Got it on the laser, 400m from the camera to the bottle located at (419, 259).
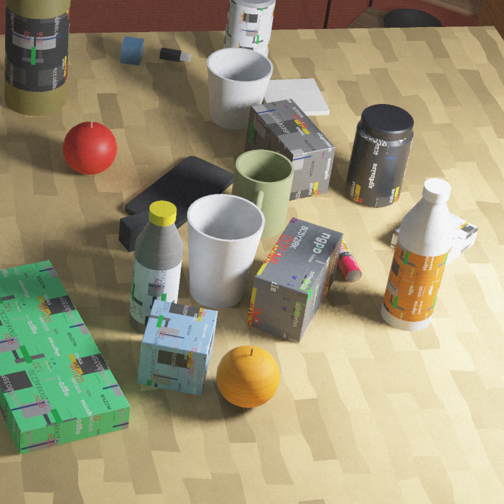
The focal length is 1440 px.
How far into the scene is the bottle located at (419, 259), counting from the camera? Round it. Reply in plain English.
About 1.6m, going by the photo. Is 400m a typo?
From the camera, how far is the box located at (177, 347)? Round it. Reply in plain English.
Around 1.6m.
